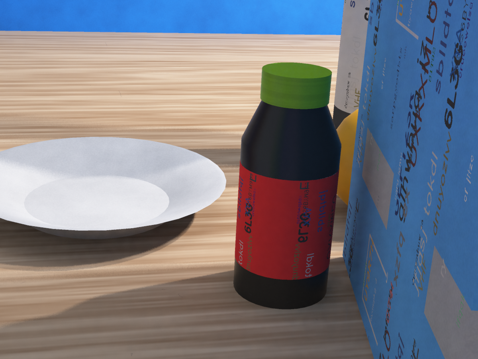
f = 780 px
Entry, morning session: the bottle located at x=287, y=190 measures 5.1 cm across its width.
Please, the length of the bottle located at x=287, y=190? 12.9 cm end to end.
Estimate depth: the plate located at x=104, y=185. Depth: 55.3 cm.
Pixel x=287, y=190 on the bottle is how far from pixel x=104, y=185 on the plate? Straight line: 20.2 cm.
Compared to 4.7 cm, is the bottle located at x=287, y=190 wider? Yes.
